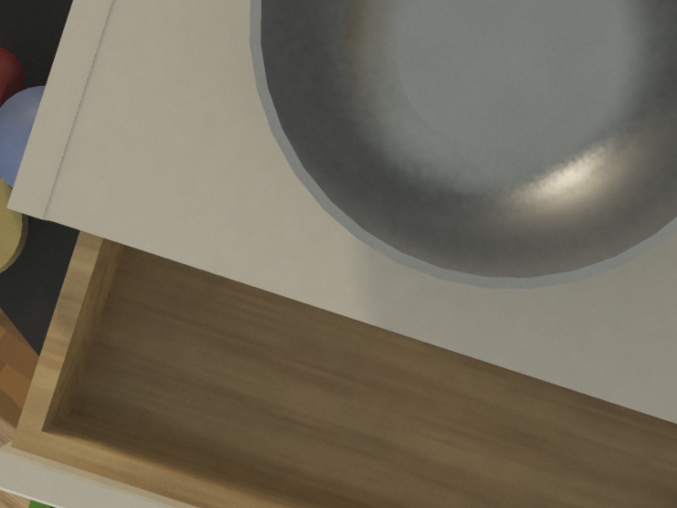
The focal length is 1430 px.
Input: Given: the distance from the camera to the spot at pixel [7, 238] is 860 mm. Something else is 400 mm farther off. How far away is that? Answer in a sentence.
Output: That comes to 1260 mm.
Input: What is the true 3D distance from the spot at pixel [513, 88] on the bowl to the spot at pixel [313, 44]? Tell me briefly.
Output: Straight line: 64 mm.
